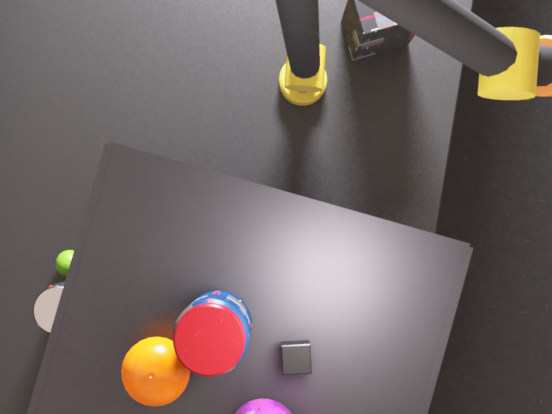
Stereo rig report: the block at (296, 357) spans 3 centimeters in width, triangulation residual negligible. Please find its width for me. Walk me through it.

Physical size = 3.0 cm (as stated)
There's nothing to calculate: the width is 3.0 cm.
